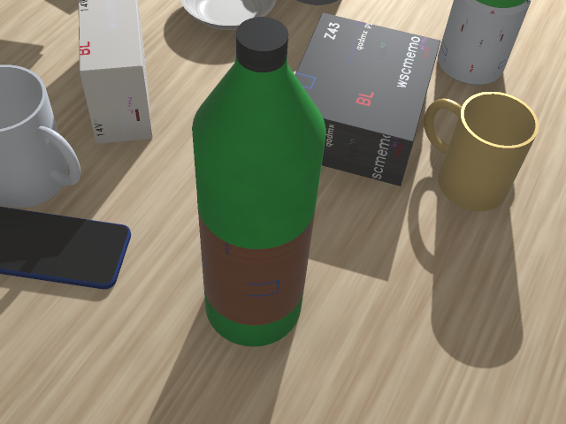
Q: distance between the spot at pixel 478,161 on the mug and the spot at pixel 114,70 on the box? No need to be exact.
About 36 cm

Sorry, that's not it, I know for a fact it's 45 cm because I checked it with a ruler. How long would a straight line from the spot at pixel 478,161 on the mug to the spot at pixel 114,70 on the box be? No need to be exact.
45 cm

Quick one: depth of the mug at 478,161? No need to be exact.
About 86 cm

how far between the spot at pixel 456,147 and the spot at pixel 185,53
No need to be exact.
About 44 cm

